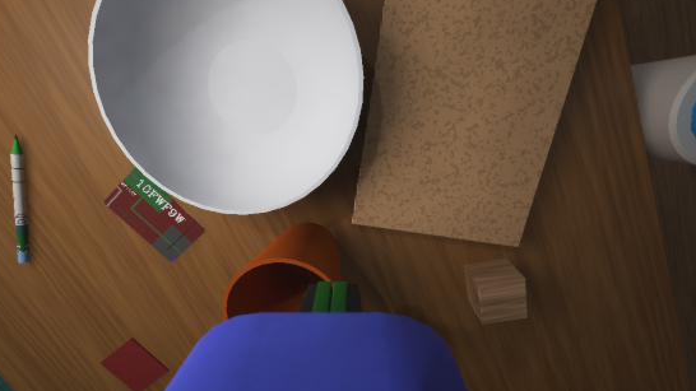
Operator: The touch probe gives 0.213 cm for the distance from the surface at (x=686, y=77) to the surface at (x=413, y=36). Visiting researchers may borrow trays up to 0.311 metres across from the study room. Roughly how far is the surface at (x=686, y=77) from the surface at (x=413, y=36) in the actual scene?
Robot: About 0.213 metres, going by the photo. Is 0.213 cm a typo?
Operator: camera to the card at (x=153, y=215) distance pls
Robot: 0.303 metres.
